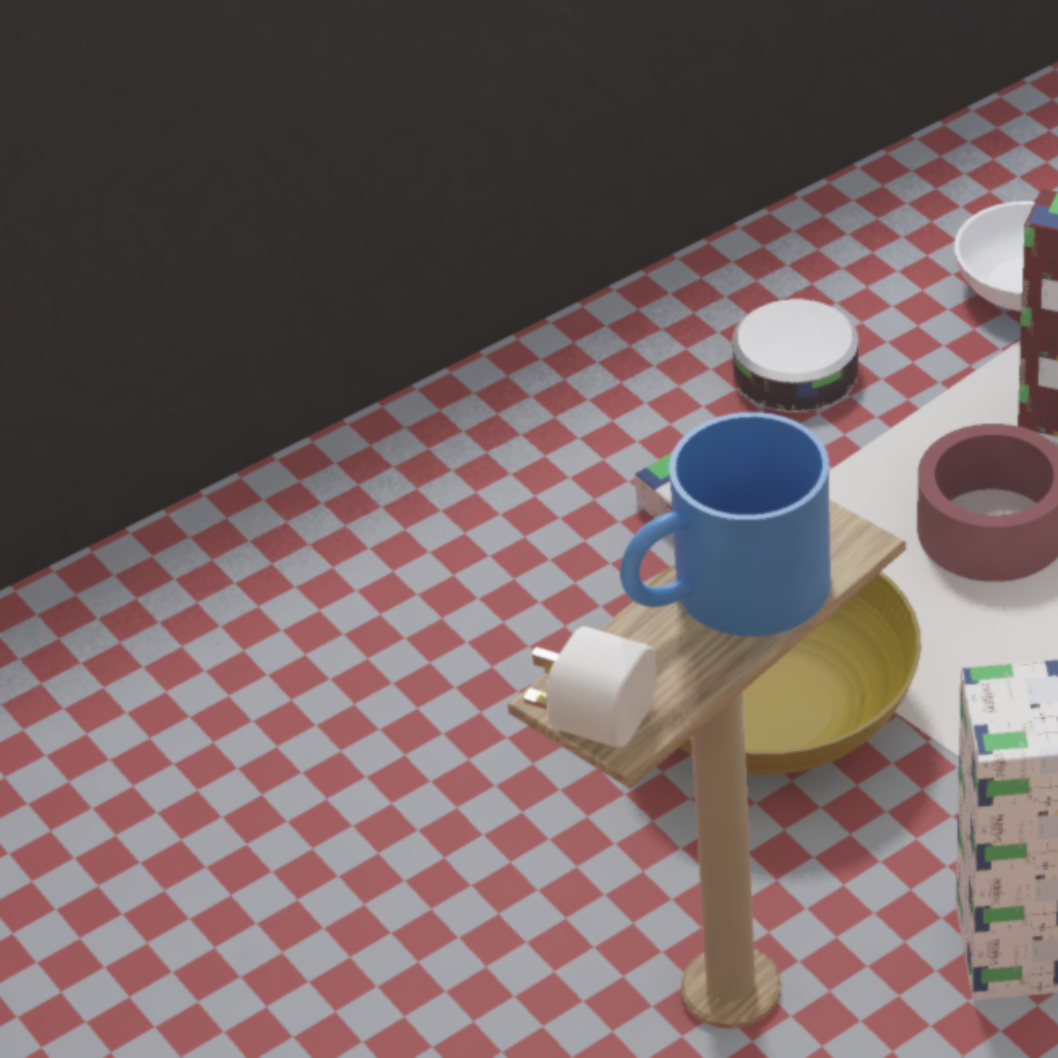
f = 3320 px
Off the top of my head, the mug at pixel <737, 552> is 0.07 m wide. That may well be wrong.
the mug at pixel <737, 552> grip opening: 0.09 m
